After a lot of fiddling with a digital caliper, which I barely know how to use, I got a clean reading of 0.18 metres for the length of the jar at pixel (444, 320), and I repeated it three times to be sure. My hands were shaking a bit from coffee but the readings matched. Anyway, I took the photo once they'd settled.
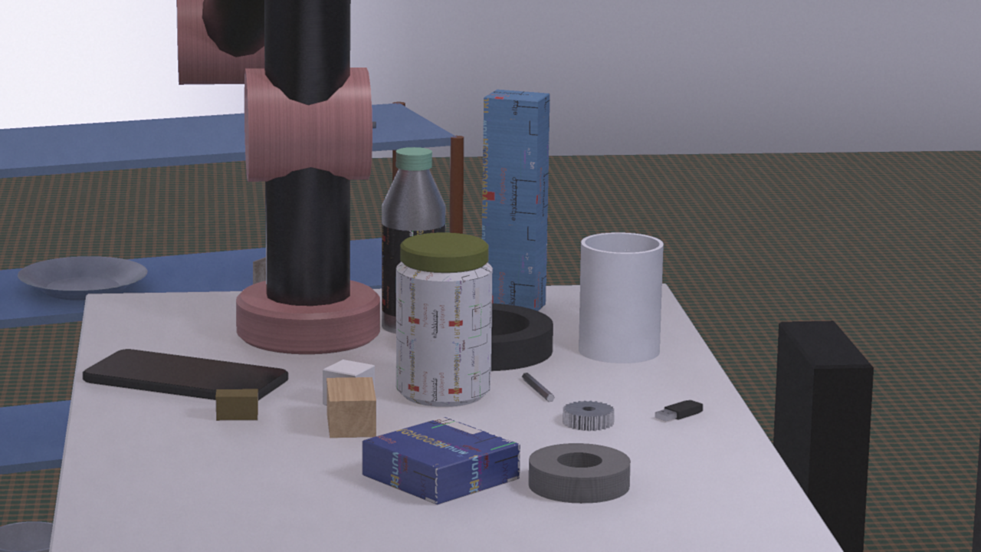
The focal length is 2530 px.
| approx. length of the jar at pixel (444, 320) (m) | 0.18 |
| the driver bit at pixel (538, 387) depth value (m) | 2.66 |
